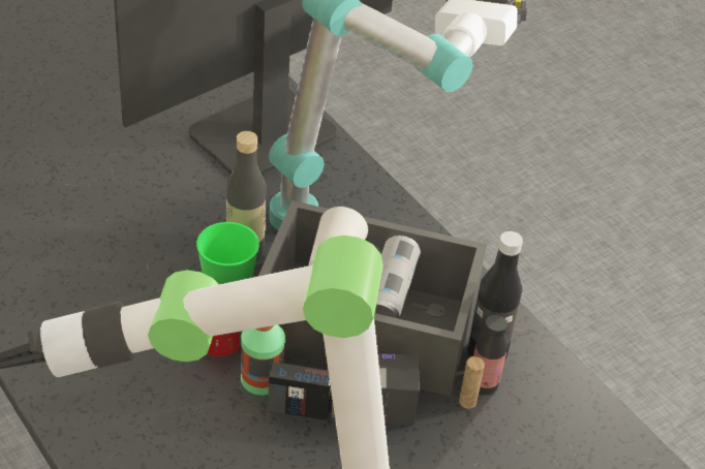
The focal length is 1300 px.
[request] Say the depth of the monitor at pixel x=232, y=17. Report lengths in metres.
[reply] 2.04 meters
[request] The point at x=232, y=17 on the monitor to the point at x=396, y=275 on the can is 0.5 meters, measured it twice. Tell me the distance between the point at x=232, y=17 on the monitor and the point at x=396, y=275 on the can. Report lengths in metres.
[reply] 0.5 meters
